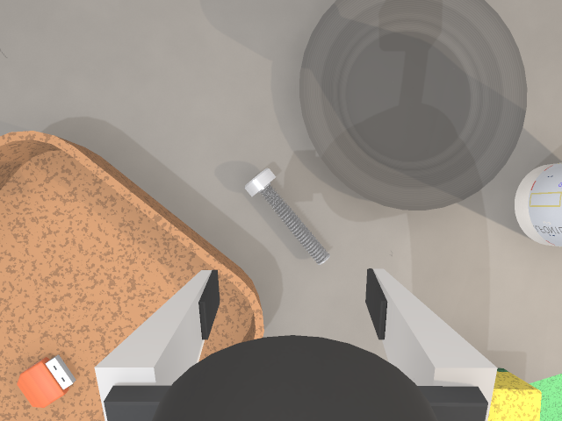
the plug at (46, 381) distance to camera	26.1cm
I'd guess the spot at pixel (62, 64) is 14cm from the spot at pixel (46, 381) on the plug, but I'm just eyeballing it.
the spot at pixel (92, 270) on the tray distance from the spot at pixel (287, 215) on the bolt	14.5cm
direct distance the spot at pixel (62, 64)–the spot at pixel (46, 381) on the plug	22.2cm
